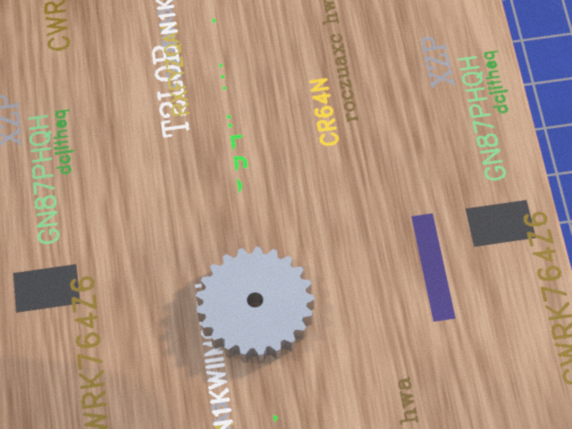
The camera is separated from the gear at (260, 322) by 27.2 inches.
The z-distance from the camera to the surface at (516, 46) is 70.5 inches.
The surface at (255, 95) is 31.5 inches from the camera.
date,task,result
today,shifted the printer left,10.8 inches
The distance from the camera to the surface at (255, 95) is 31.5 inches.
